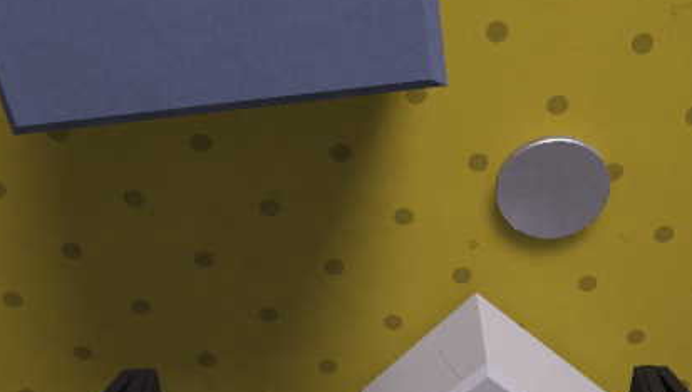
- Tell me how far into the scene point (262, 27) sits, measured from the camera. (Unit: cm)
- around 7.4 centimetres
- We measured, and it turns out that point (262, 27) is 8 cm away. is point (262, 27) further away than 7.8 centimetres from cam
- yes
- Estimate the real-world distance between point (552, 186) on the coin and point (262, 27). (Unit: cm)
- around 7.3 centimetres
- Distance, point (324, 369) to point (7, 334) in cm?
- around 6 centimetres
